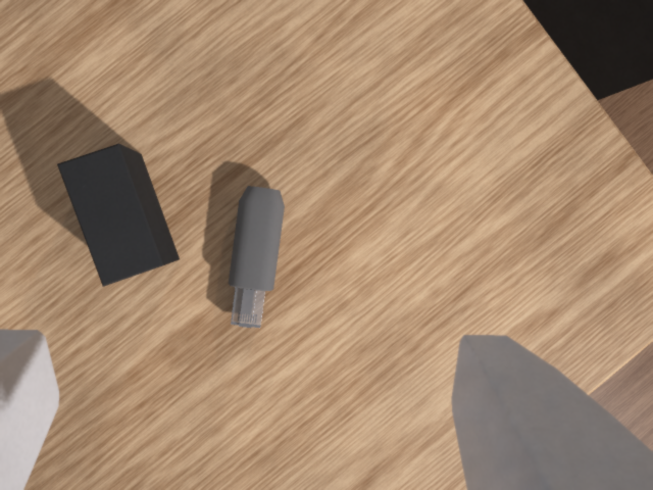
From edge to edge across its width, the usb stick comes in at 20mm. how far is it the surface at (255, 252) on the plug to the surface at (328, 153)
51mm

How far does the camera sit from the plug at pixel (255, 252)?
223mm

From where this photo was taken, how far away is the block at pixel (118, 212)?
200mm

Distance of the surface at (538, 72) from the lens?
242mm

